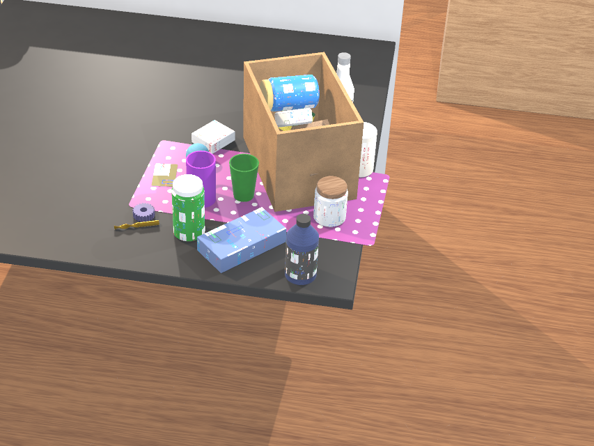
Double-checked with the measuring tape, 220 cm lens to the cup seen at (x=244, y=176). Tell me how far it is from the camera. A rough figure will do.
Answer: 220 cm
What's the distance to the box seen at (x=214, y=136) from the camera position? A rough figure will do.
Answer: 237 cm
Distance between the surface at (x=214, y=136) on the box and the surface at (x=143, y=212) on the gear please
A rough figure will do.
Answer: 27 cm
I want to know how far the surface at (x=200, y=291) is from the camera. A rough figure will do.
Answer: 280 cm
